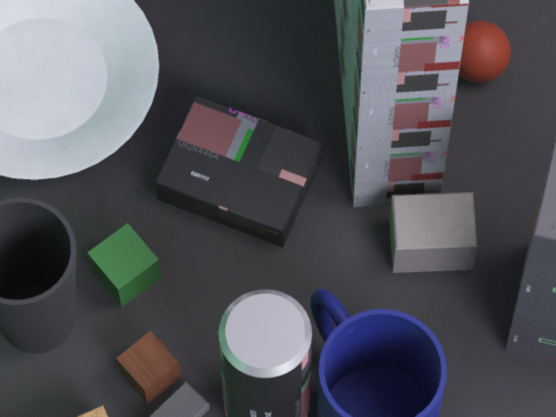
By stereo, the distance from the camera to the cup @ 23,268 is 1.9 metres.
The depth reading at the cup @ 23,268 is 1.9 metres.
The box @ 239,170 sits 1.93 metres from the camera.
